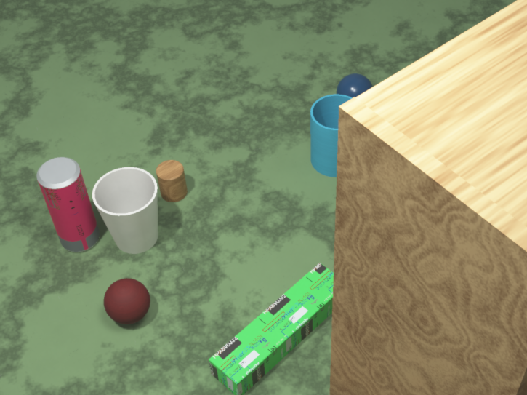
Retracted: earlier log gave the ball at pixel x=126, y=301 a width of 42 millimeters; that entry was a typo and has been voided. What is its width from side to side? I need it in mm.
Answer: 55
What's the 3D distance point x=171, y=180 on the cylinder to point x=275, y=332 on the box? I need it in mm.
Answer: 277
